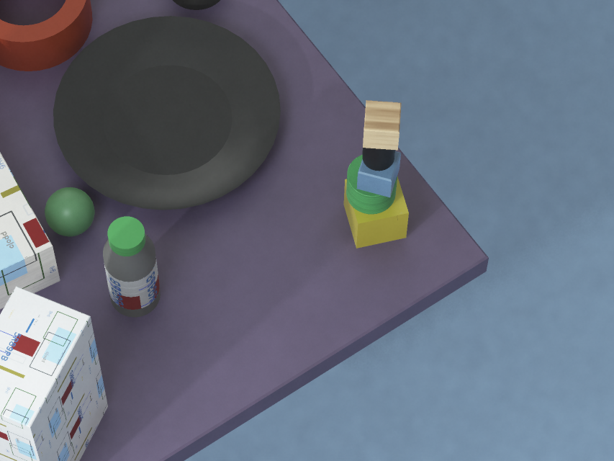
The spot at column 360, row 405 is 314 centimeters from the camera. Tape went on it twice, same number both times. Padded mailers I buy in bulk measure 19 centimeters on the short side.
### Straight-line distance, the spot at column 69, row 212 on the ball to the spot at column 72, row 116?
15 centimeters

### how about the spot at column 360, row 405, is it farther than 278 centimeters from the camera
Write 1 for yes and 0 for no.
1

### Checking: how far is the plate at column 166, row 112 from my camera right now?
232 centimeters

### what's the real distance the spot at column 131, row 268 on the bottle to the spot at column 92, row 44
35 centimeters

